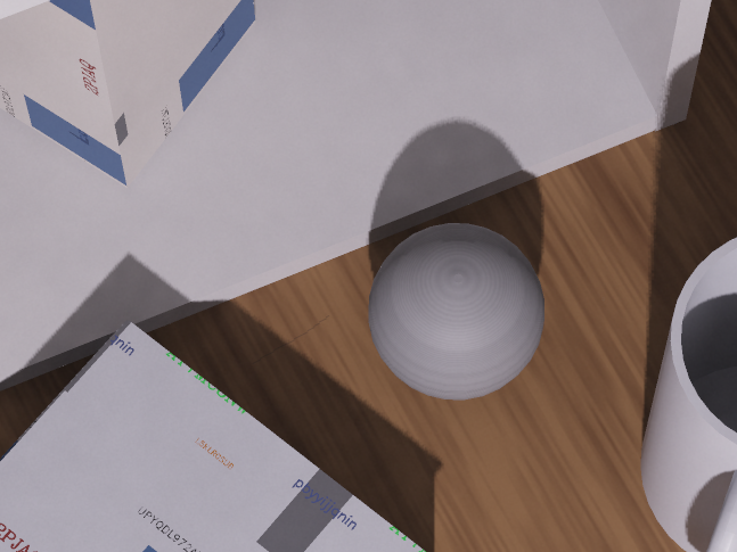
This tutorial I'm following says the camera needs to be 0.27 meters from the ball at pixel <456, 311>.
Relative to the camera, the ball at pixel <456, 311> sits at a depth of 0.953 meters.
